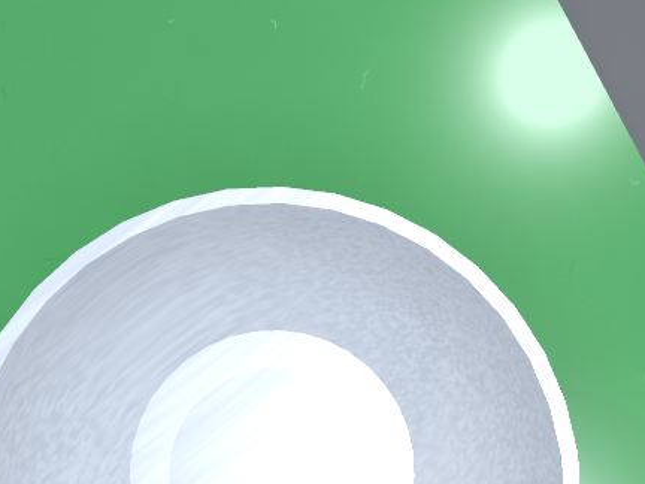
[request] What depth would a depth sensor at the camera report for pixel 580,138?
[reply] 0.242 m
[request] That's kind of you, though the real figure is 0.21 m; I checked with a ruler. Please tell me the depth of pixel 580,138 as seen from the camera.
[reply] 0.21 m
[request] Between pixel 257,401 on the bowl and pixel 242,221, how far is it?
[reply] 0.039 m
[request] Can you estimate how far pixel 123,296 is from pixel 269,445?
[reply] 0.04 m
